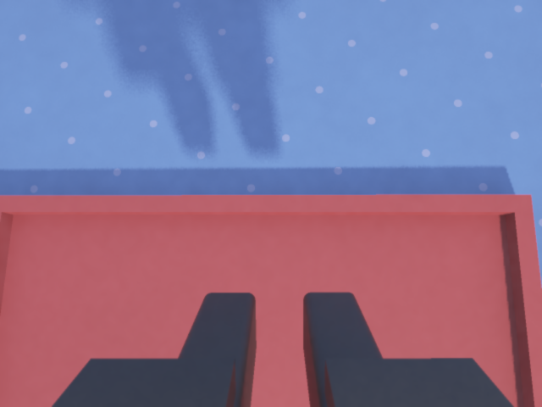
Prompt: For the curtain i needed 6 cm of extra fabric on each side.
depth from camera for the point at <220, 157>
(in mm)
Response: Maybe 174 mm.

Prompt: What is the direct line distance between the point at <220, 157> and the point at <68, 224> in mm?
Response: I'd say 71 mm.

